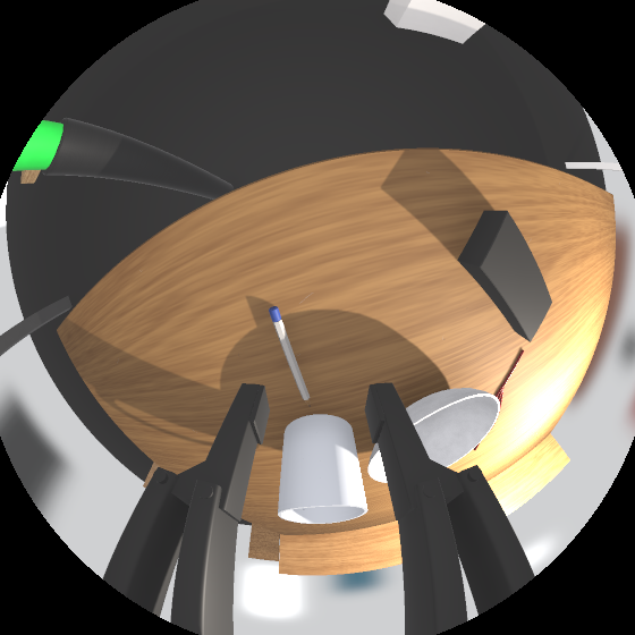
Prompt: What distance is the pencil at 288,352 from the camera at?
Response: 17.4 centimeters

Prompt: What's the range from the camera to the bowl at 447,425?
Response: 23.5 centimeters

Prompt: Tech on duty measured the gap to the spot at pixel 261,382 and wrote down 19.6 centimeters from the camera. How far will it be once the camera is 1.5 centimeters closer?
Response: 18.1 centimeters

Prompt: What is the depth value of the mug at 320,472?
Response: 15 centimeters

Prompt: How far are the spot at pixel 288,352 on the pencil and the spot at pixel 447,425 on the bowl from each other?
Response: 25.4 centimeters

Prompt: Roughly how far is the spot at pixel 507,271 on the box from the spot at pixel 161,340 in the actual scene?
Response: 33.3 centimeters

